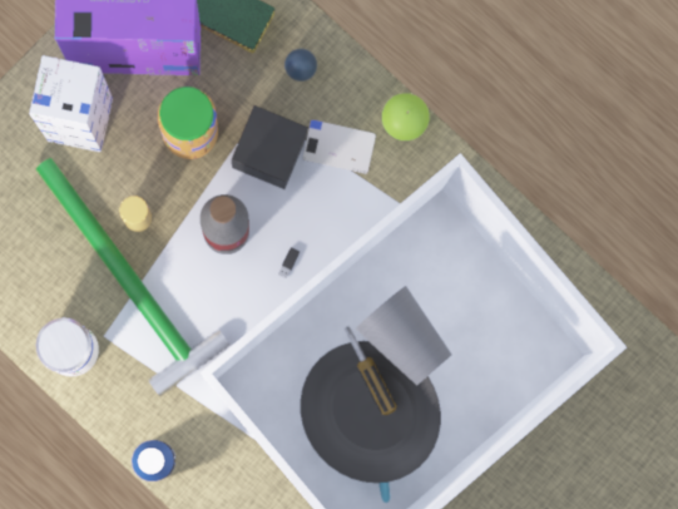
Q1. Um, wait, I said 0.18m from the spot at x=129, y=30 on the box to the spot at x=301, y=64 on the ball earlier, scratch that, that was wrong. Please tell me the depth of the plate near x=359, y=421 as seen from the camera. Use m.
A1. About 2.32m

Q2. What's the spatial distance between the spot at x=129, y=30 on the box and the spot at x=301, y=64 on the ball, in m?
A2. About 0.27m

